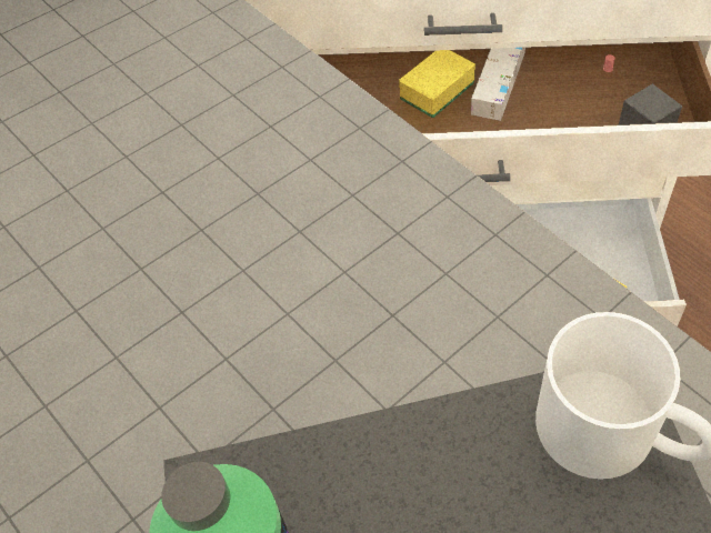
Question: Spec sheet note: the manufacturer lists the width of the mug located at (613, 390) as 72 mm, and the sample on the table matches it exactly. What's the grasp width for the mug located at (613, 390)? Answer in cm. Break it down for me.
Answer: Real span = 7.2 cm (from the question)
No estimate is needed, so the answer is 7.2 cm.
